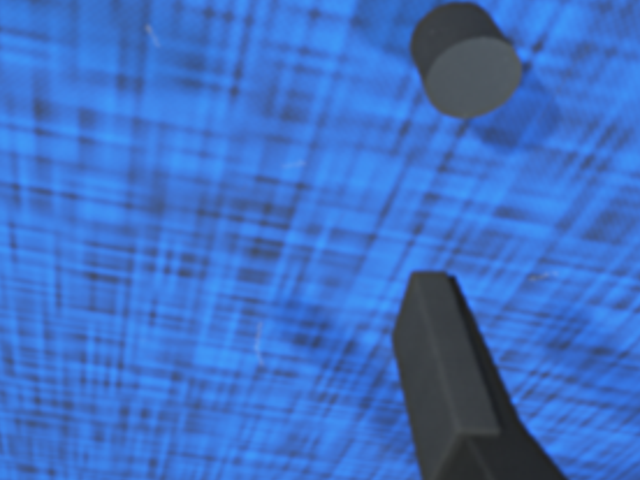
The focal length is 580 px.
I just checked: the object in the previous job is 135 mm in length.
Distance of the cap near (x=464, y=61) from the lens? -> about 122 mm
